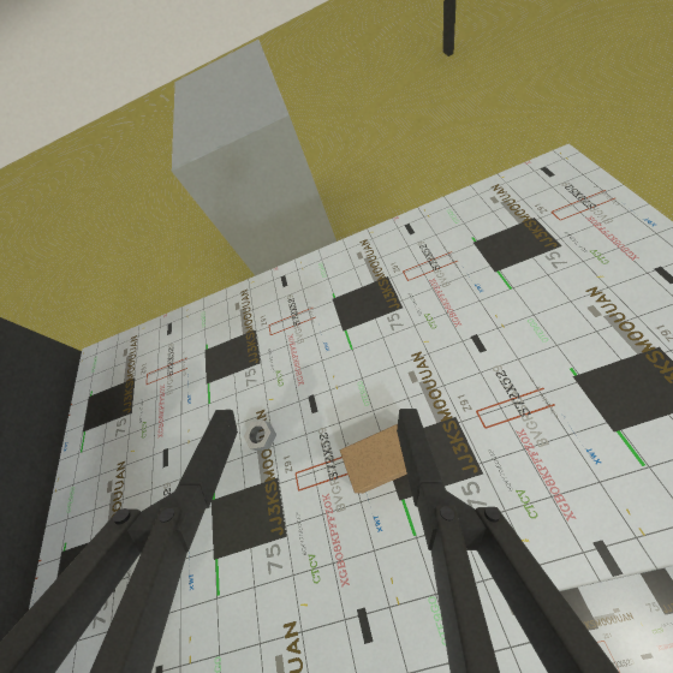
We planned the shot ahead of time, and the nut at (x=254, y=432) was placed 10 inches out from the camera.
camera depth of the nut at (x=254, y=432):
10 inches.
